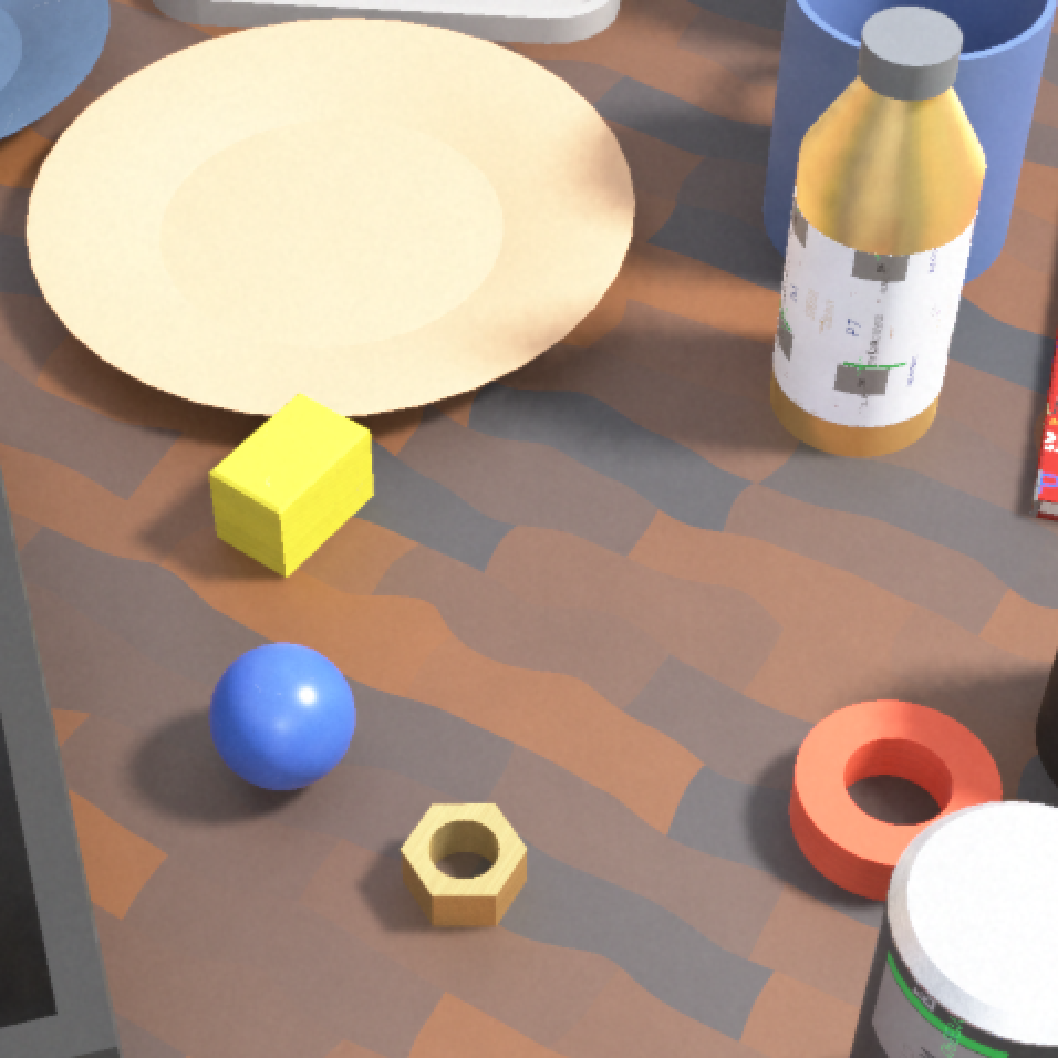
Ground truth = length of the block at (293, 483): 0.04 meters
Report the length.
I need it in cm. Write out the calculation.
Real size ≈ 4.0 cm (your figure)
Answer: 4.0 cm
